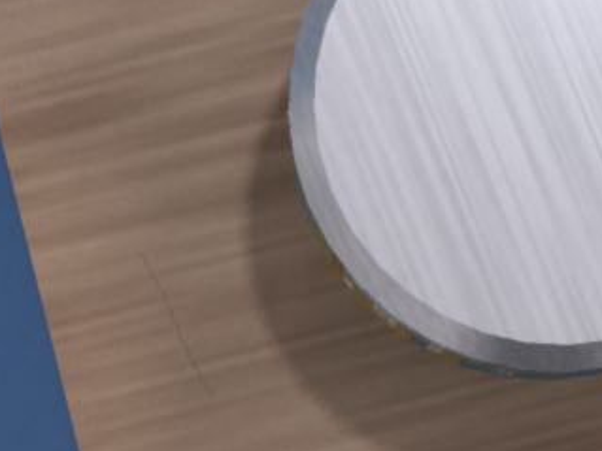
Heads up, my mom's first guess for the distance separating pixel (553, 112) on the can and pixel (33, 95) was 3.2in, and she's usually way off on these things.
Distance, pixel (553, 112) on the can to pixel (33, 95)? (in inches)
~3.6in.

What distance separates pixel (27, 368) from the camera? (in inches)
~18.8in.

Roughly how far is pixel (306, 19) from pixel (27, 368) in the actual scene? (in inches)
~3.1in.

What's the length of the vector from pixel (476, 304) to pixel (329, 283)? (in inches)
~1.7in.

